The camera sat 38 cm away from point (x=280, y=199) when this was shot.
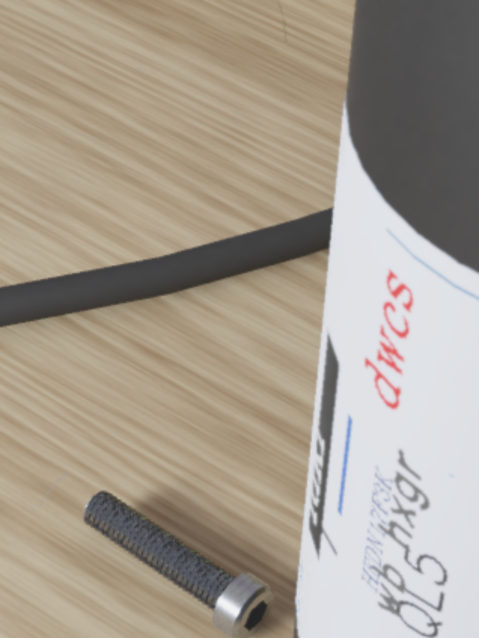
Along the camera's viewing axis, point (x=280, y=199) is 38 cm out.
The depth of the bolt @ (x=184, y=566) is 30.7 cm.
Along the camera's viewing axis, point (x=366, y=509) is 22.2 cm out.
